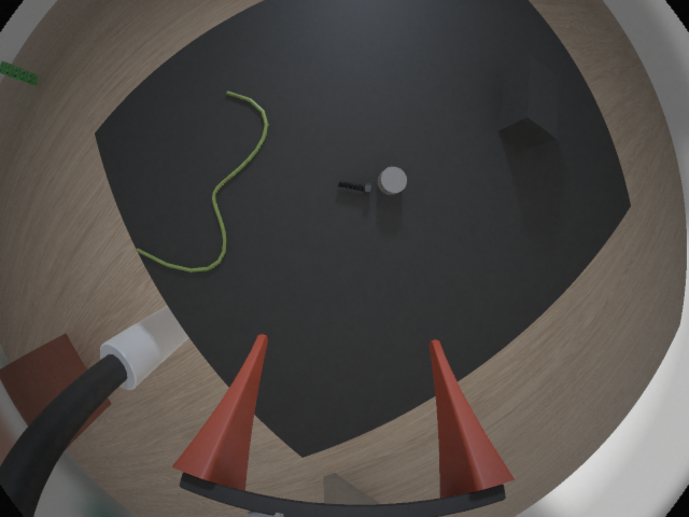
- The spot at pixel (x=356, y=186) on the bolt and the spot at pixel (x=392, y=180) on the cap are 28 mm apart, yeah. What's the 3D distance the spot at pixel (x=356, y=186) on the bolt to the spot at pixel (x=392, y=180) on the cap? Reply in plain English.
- The direct distance between the spot at pixel (x=356, y=186) on the bolt and the spot at pixel (x=392, y=180) on the cap works out to 28 mm.
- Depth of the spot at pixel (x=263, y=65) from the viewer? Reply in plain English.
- The spot at pixel (x=263, y=65) sits 178 mm from the camera.
